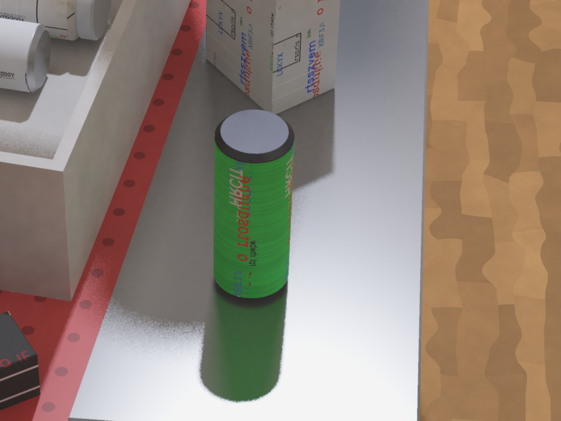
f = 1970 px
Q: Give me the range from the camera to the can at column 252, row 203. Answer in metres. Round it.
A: ~1.3 m
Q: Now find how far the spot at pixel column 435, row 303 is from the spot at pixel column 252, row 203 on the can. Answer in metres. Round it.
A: ~1.2 m
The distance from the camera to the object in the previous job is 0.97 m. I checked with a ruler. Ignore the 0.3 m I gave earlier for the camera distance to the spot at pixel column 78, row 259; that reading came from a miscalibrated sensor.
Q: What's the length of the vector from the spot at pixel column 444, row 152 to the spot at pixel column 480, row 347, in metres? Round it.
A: ~0.4 m
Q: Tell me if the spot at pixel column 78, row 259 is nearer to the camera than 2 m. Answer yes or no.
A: yes
